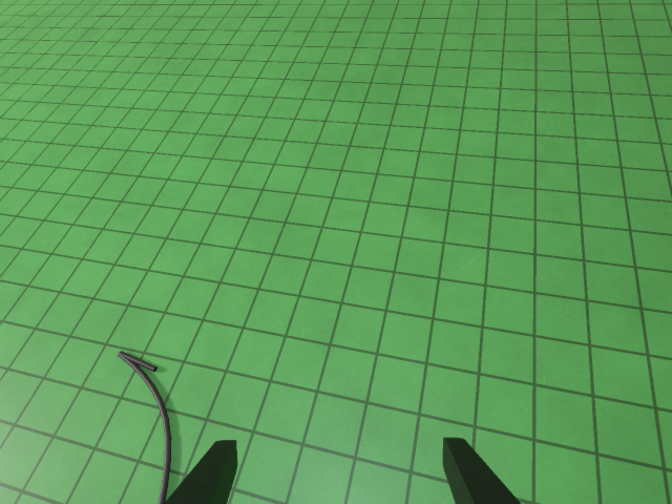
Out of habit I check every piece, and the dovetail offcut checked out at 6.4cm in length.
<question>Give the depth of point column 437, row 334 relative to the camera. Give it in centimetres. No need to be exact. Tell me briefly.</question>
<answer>30cm from the camera.</answer>
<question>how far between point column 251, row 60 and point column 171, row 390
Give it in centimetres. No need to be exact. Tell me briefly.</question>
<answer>About 40cm apart.</answer>
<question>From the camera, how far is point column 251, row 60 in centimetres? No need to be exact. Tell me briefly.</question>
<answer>It's roughly 53cm from the lens.</answer>
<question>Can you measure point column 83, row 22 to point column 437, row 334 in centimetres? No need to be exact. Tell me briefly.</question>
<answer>Straight line: 68cm.</answer>
